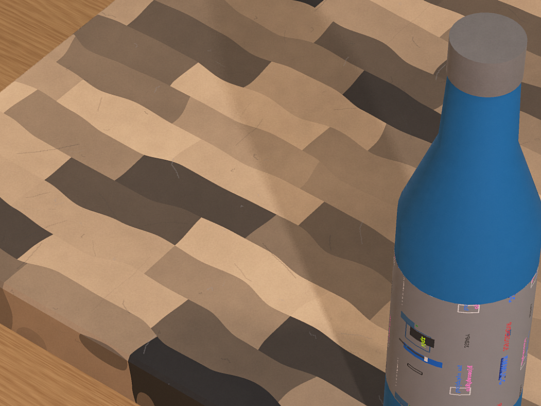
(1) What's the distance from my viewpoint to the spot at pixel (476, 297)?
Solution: roughly 103.9 centimetres
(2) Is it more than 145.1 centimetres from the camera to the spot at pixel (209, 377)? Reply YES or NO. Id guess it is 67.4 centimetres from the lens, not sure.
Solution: NO
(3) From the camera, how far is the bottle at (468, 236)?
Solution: roughly 102.1 centimetres
